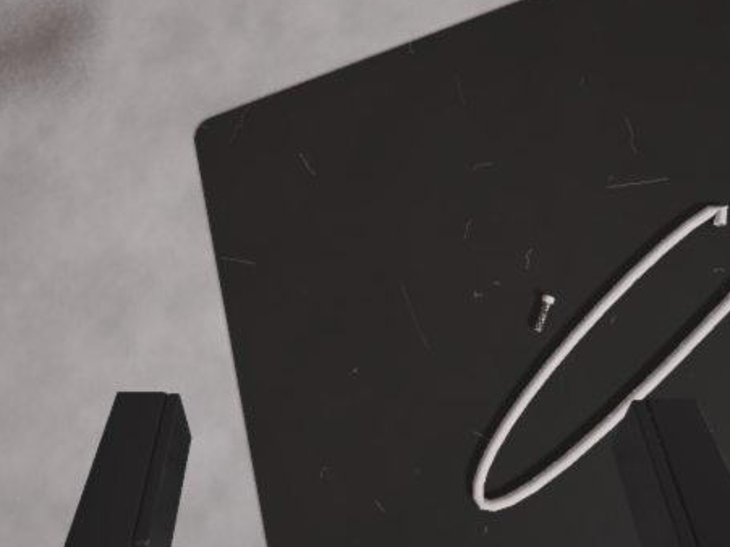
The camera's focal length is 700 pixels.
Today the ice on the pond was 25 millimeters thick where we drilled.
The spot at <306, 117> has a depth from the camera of 469 millimeters.
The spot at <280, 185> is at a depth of 466 millimeters.
